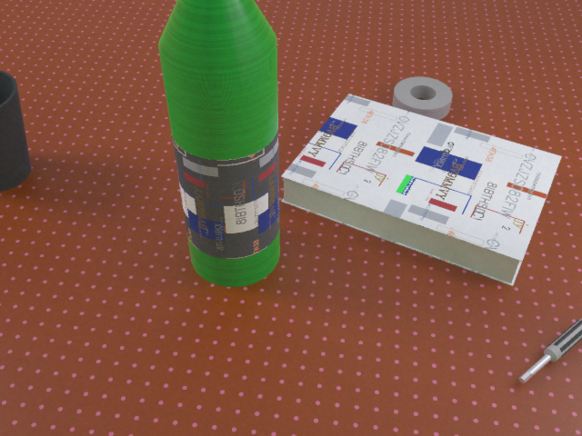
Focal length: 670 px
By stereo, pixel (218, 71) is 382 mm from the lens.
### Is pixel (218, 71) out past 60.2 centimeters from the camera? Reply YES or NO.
NO.

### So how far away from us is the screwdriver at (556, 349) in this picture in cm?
46.3 centimeters.

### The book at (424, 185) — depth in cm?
55.6 centimeters.

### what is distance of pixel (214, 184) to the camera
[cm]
44.2 centimeters.

